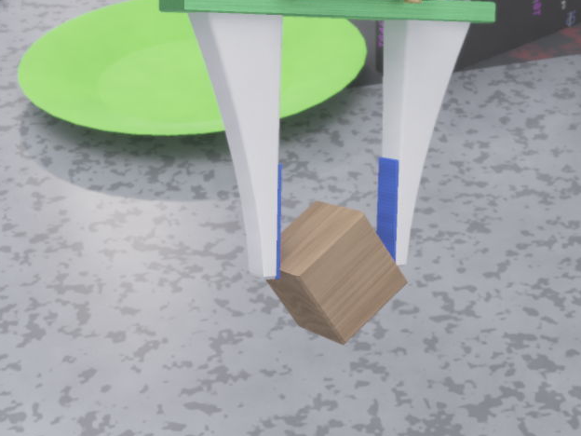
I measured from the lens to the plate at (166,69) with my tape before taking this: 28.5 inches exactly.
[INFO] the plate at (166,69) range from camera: 28.5 inches
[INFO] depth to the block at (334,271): 12 inches
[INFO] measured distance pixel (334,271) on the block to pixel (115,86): 16.8 inches
